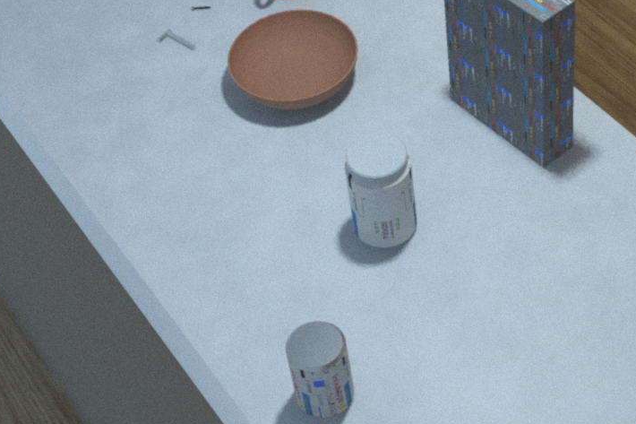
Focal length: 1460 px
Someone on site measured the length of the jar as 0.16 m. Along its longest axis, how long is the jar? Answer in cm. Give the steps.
Actual span = 16.0 cm (your figure)
So the length is 16.0 cm.
